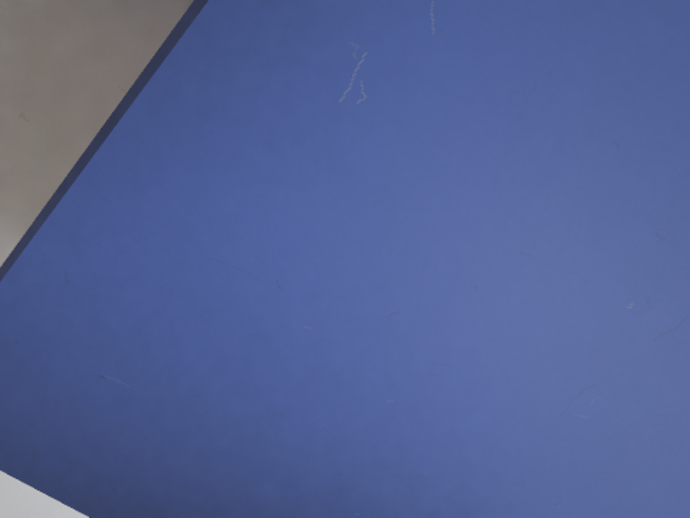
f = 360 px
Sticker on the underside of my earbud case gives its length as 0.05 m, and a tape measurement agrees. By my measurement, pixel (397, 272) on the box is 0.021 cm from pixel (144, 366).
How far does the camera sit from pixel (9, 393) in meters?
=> 0.027 m
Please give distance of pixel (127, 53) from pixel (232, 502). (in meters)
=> 0.116 m
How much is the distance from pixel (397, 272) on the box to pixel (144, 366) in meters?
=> About 0.021 m, going by the photo. Is 0.021 cm a typo?
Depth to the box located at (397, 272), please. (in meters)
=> 0.025 m
